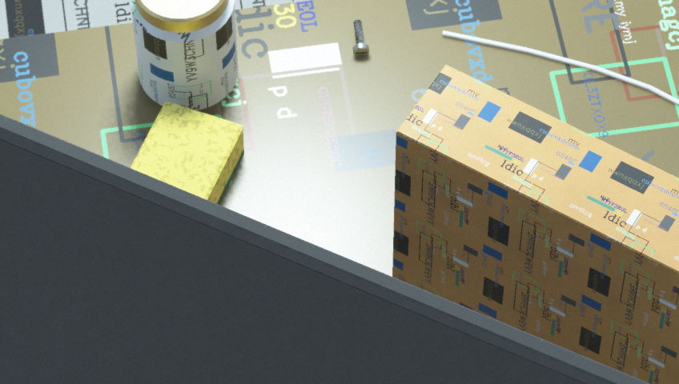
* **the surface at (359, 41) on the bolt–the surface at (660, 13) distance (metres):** 0.22
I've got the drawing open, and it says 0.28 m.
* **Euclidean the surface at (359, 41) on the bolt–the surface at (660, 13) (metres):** 0.28
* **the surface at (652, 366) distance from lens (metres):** 1.92
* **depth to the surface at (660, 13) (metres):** 2.43
